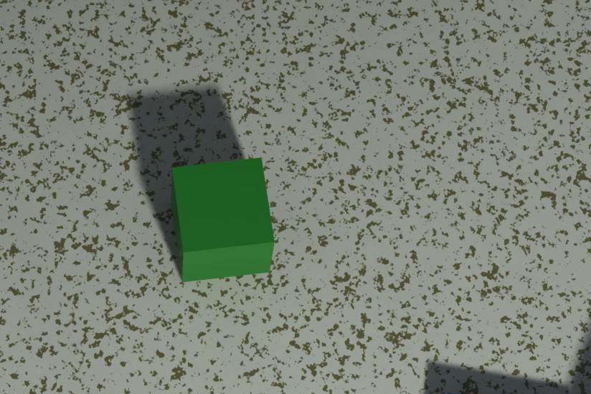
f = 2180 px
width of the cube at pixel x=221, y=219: 0.034 m
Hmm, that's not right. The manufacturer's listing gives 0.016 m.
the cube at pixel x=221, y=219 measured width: 0.016 m
